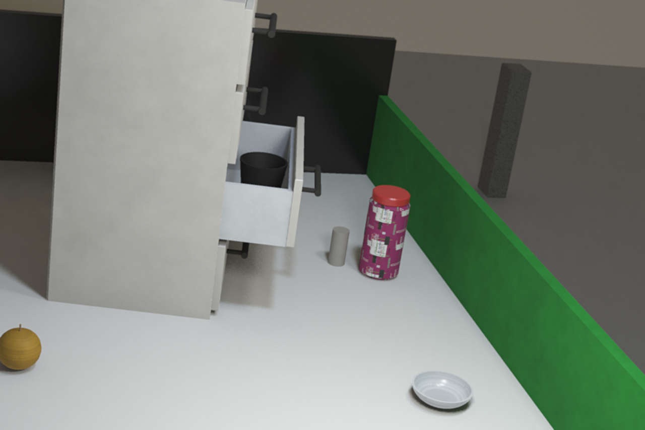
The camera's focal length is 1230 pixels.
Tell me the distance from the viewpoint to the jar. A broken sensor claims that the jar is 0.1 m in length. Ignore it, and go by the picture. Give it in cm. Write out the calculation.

Physical size ≈ 16.3 cm
Edges: (377, 279), (392, 186)
Apparent size = √((392 − 377)² + (279 − 186)²) = 94 px
Depth = focal length × physical size ÷ apparent size = 1230 × 16.3 ÷ 94 = 213.3 cm
